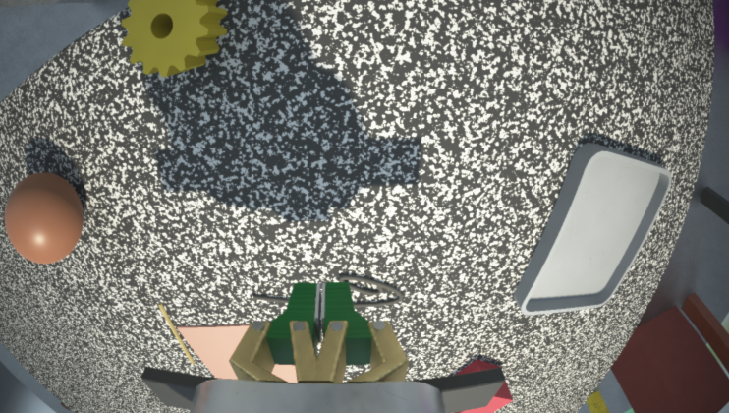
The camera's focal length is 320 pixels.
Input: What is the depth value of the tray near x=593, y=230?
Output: 191 mm
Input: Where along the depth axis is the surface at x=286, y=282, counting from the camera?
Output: 195 mm
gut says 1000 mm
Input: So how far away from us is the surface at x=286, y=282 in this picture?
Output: 195 mm
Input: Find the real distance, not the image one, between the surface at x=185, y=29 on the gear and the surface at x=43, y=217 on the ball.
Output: 128 mm
